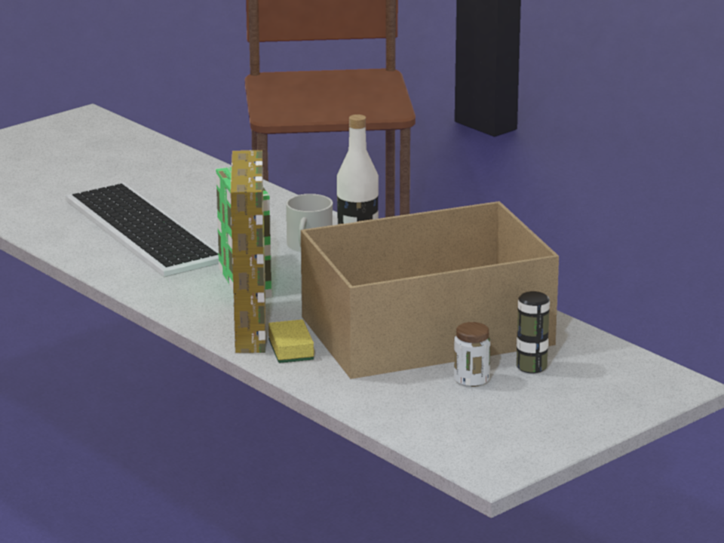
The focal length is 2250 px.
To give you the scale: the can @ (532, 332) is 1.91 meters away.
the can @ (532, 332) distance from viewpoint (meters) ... 1.91
